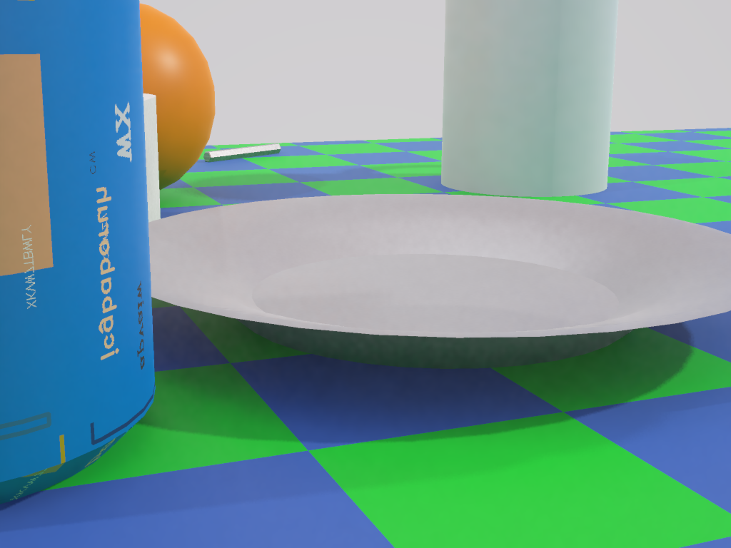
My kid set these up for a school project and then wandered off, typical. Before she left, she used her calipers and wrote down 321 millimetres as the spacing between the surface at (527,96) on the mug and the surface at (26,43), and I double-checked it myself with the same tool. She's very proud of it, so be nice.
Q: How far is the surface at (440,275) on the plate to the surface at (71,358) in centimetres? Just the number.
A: 14.4
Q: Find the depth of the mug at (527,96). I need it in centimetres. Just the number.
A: 43.4
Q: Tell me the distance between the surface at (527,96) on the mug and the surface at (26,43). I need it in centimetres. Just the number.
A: 32.1
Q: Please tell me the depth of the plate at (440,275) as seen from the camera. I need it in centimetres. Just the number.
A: 27.9
